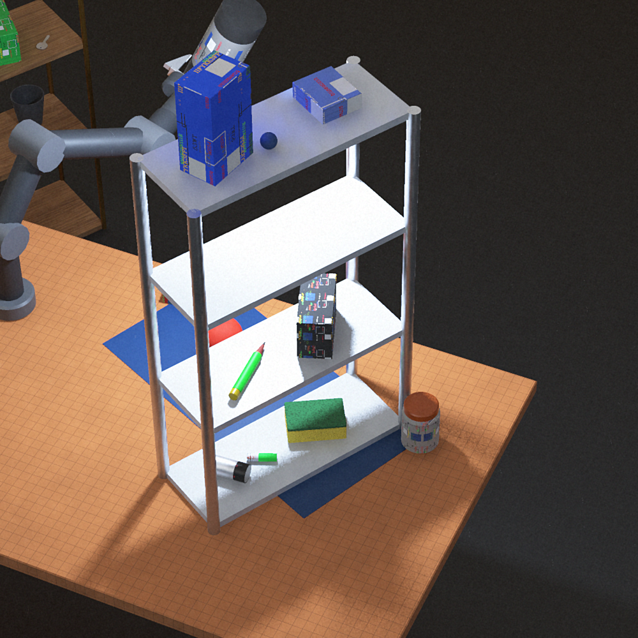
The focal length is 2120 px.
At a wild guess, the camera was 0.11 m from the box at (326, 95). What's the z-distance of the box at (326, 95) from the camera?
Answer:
Maybe 3.12 m.
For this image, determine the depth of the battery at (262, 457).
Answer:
Around 3.54 m.
